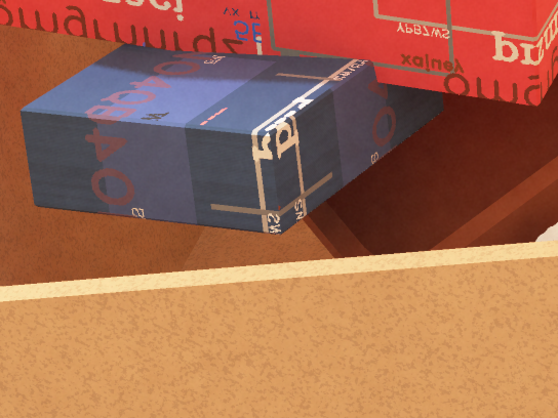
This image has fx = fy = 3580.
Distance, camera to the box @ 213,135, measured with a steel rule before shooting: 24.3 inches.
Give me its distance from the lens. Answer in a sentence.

The range from the camera to the box @ 213,135 is 24.3 inches.

